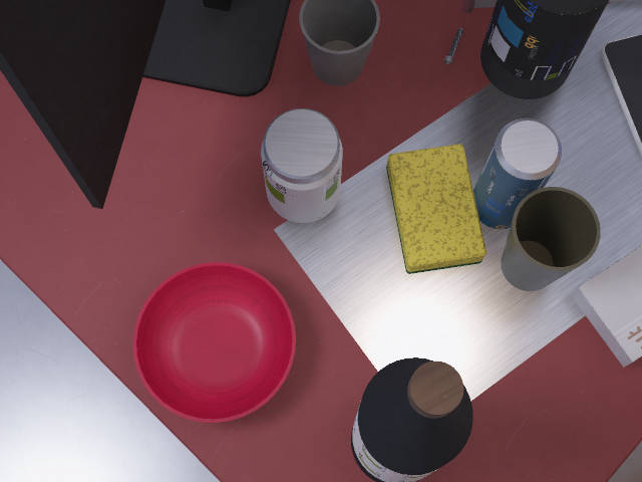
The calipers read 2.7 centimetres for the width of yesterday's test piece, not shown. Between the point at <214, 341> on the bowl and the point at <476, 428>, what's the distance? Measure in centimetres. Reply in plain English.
24 centimetres or so.
